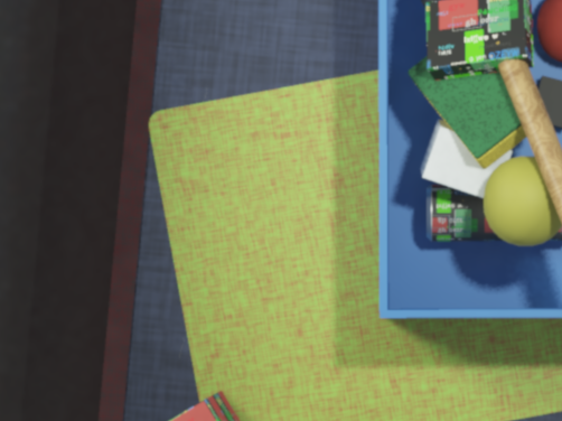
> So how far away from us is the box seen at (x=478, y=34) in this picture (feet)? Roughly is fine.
About 7 feet from the camera.
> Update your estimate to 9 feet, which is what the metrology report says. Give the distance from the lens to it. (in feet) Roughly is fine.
Depth: 9 feet.
